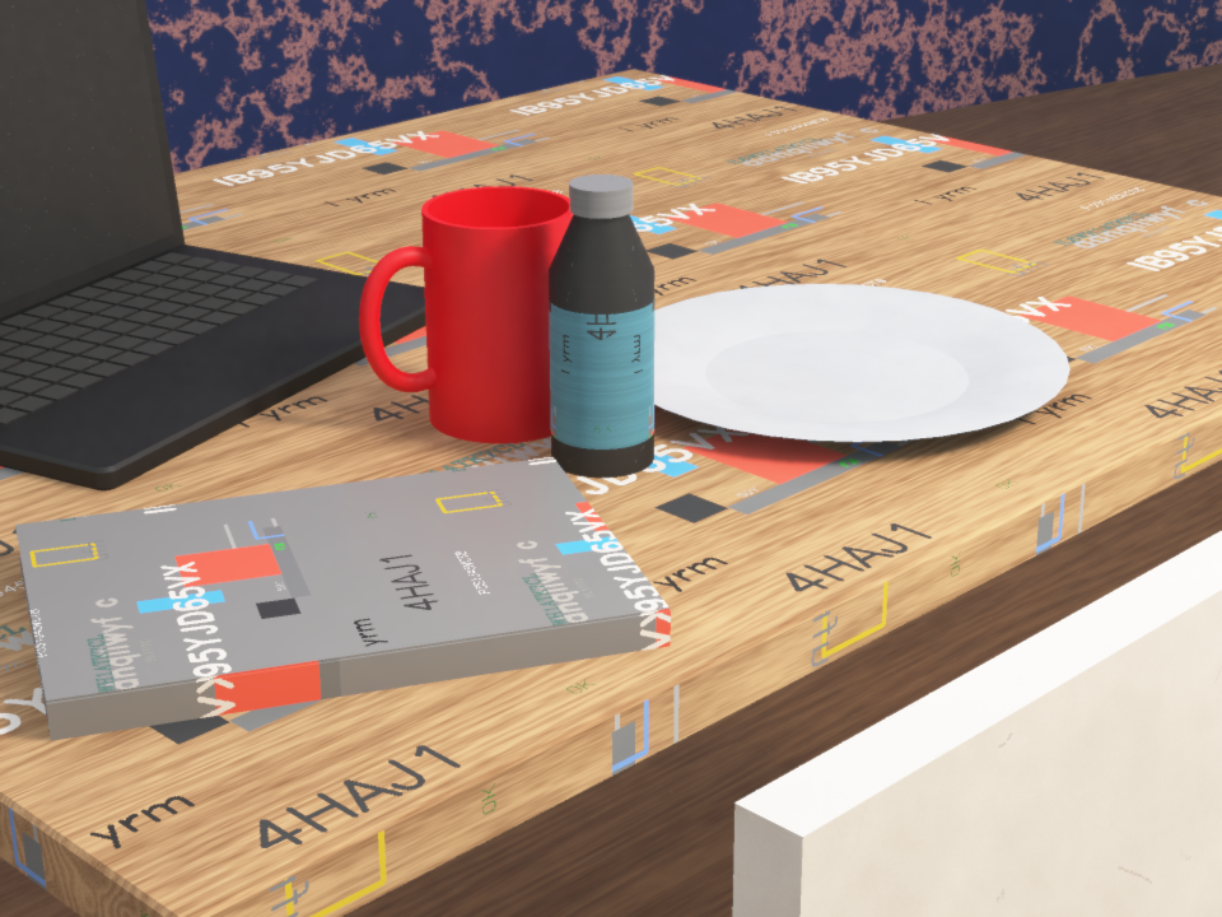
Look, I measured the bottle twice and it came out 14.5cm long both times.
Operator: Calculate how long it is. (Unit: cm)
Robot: That's given as 14.5cm.
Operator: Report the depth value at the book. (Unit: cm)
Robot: 91.9cm.
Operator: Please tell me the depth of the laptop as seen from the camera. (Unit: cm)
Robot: The camera is 132.9cm from the laptop.
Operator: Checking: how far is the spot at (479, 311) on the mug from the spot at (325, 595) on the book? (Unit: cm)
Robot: I get 22.1cm.
